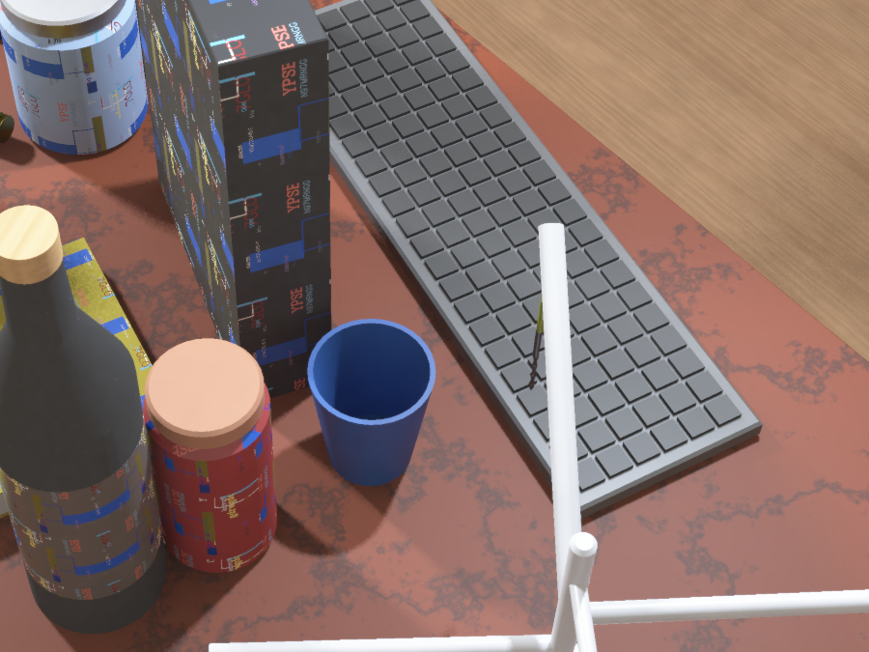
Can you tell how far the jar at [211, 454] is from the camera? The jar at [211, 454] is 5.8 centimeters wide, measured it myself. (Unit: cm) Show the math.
Actual size ≈ 5.8 cm, as given
Endpoints: (152, 464), (272, 445)
Apparent size = √((272 - 152)² + (464 - 445)²) = 121 px
Focal length ≈ 1760 px
Distance = focal length · actual size / apparent size = 1760 · 5.8 / 121 = 84.4 cm
